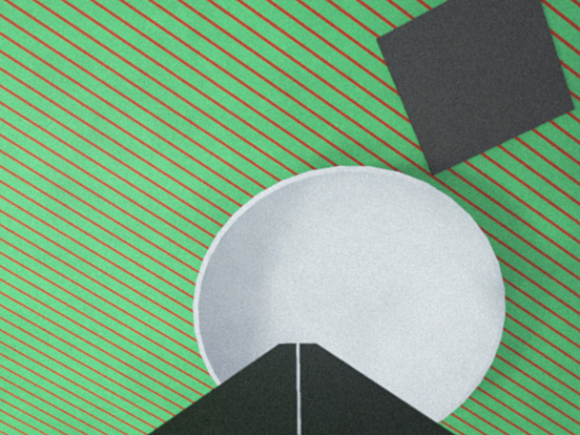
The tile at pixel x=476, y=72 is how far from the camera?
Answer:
Depth: 21cm.
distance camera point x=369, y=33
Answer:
21cm, roughly.
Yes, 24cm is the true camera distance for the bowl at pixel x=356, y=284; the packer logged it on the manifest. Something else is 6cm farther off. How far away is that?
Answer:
That comes to 30cm.
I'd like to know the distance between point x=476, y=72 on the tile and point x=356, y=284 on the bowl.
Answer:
Straight line: 16cm.
